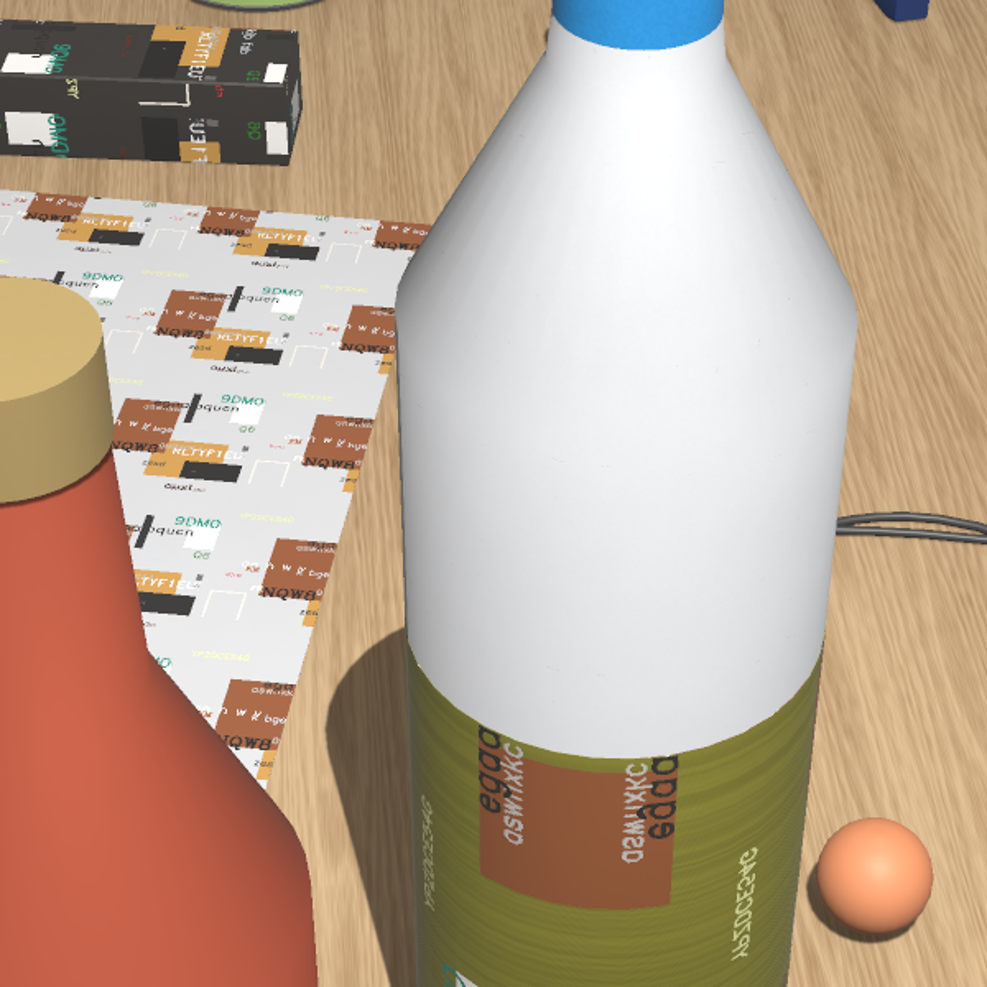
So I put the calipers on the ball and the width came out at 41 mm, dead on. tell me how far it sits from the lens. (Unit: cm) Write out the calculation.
Actual size ~ 4.1 cm (from the question)
Opposite edges: (816, 876), (931, 876)
Apparent size = 931 - 816 = 115 px
Focal length ~ 2500 px
Depth = focal length * actual size / apparent size = 2500 * 4.1 / 115 = 89.1 cm
